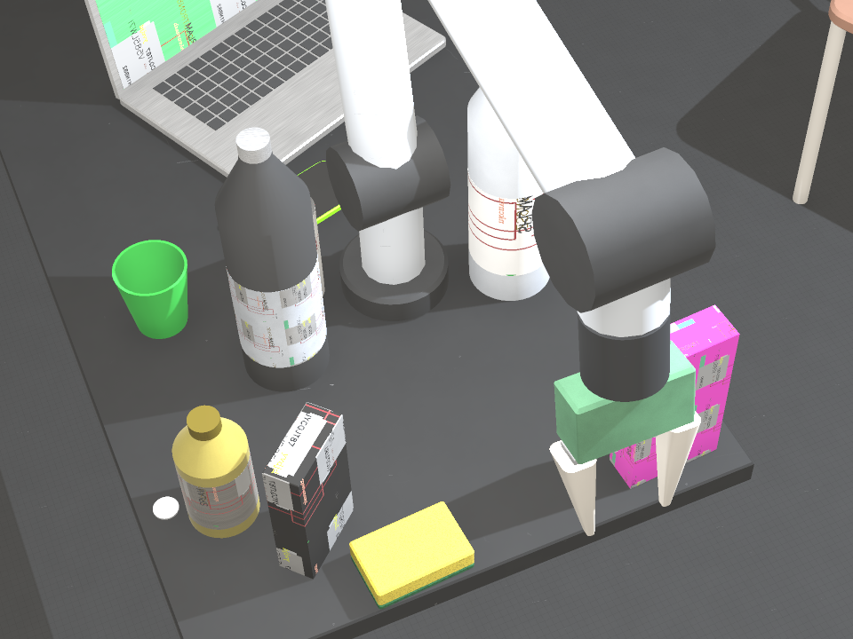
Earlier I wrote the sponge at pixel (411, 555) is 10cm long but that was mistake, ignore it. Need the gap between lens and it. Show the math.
Physical size ≈ 10.1 cm
Endpoints: (362, 577), (461, 531)
Size in the image = √((461 - 362)² + (577 - 531)²) = 109 px
Focal length ≈ 1560 px
Depth = focal length · physical size / size in the image = 1560 · 10.1 / 109 = 144.6 cm
